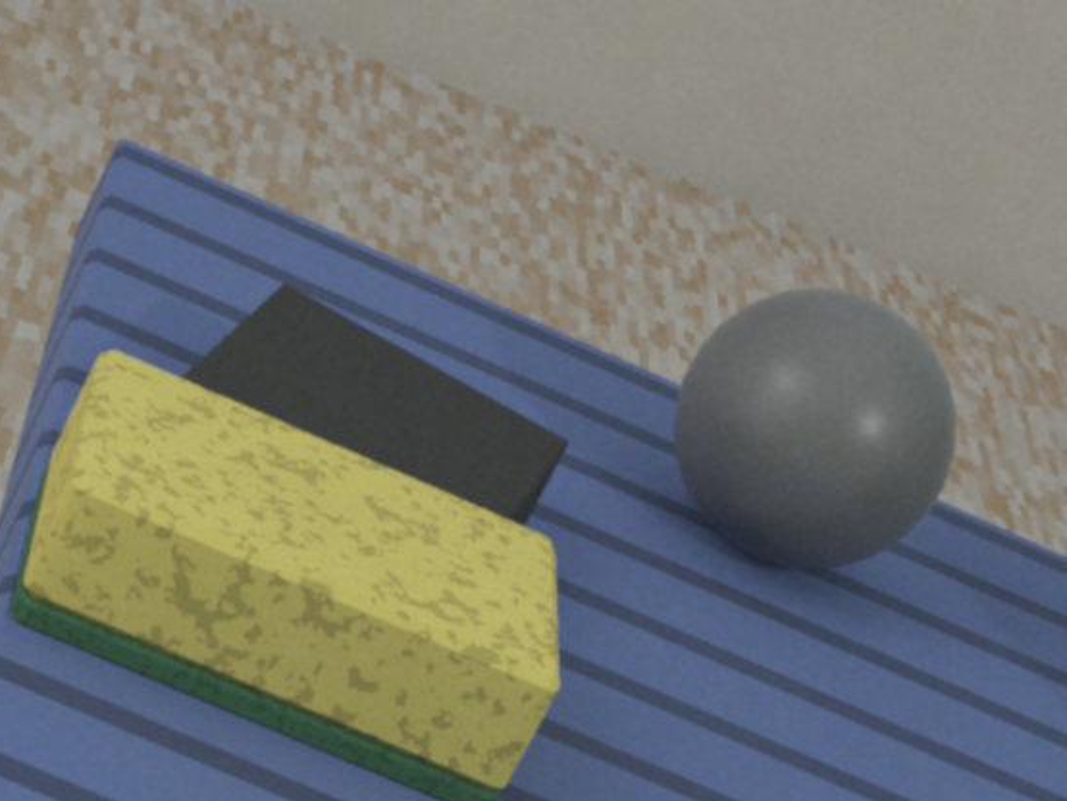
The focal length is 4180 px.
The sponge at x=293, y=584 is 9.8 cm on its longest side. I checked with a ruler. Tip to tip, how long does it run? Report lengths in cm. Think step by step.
True span = 9.8 cm (given)
Answer: 9.8 cm
